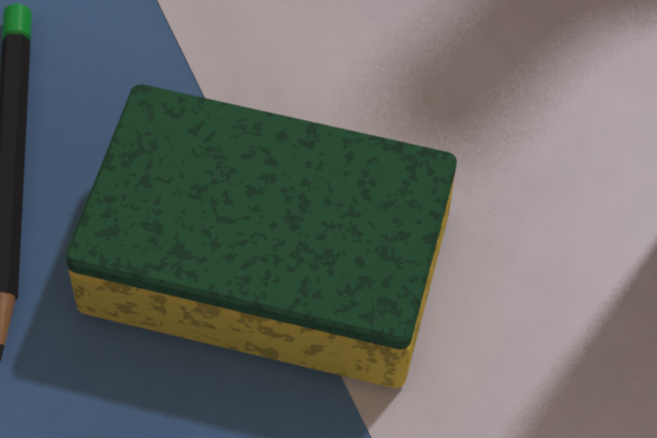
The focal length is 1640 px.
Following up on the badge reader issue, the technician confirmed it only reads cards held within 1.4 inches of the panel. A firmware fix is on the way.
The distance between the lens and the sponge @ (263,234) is 16 inches.
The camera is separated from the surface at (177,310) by 16 inches.
